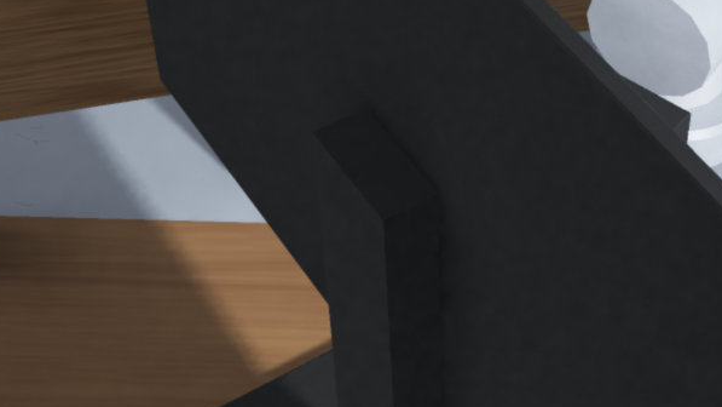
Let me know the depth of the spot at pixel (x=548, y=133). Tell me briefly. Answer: Somewhere near 60.4 cm.
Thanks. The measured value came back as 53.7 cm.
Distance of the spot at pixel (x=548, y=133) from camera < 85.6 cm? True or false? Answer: true
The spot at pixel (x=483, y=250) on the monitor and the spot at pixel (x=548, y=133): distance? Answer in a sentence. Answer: It comes to 9.6 cm.
